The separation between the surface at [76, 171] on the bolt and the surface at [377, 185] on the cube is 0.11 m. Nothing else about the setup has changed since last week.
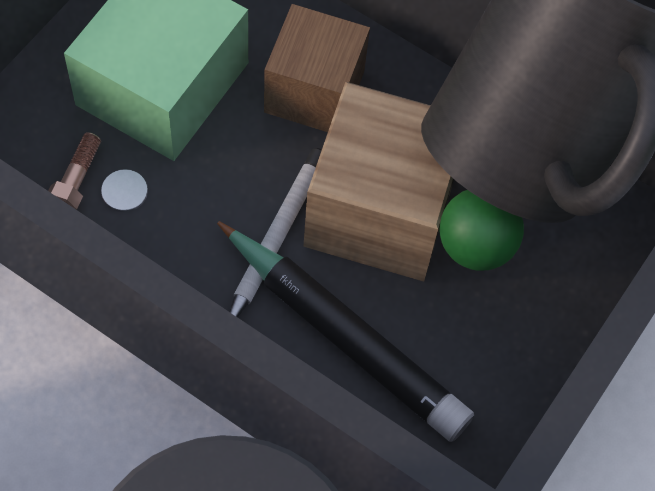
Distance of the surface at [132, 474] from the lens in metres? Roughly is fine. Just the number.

0.34

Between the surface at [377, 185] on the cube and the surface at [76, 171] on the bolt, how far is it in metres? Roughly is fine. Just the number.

0.11

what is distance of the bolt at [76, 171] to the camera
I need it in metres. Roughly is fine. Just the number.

0.5

